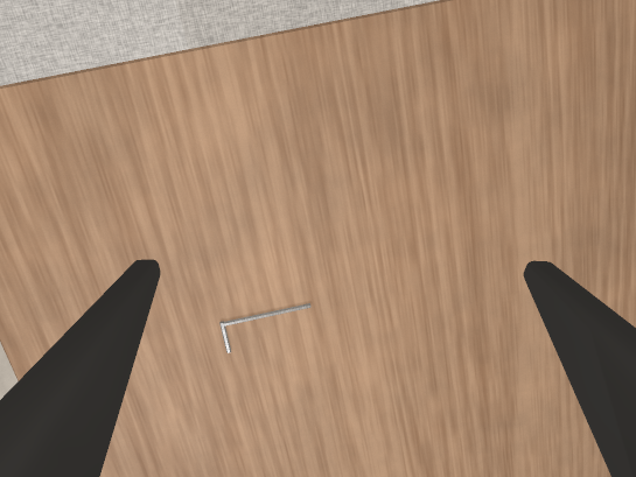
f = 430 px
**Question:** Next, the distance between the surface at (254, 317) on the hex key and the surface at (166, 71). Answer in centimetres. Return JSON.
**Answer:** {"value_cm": 18.4}

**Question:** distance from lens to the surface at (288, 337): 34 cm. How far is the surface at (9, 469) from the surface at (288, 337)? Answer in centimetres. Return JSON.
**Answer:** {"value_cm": 28.6}

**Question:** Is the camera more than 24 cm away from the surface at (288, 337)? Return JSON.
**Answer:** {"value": true}

